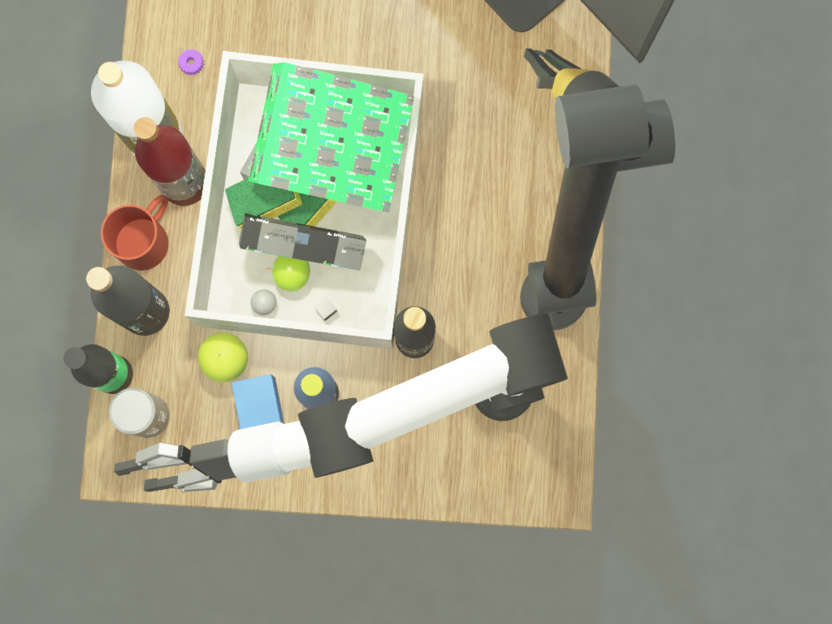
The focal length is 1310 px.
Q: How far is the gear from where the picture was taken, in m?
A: approximately 2.06m
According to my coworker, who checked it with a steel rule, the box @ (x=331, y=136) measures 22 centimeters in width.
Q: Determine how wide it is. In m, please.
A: 0.22m
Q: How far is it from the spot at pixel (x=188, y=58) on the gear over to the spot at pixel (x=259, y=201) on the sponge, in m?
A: approximately 0.32m
